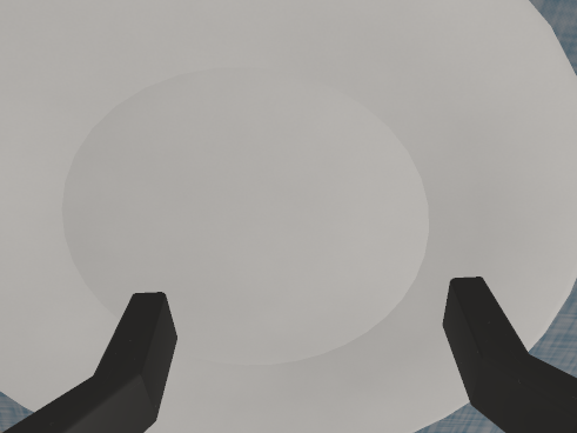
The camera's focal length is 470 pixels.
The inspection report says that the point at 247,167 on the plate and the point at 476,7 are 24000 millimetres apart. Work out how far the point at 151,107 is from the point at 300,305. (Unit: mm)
I'd say 106 millimetres.
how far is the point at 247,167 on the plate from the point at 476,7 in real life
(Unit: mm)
It looks closer to 91 millimetres, so I'd double-check that 24000 millimetres.
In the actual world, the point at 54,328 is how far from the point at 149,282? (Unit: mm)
About 47 millimetres.
